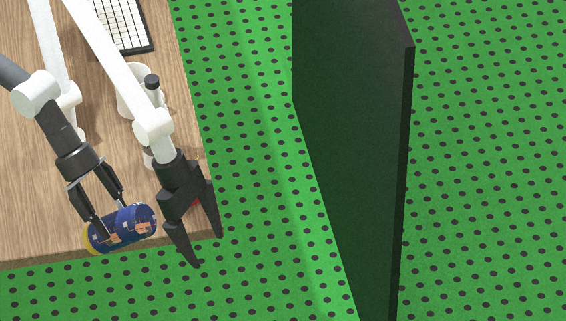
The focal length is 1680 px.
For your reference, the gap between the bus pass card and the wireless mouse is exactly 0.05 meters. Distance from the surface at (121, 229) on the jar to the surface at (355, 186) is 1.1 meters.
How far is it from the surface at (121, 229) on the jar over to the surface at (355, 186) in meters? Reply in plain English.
I get 1.1 meters.
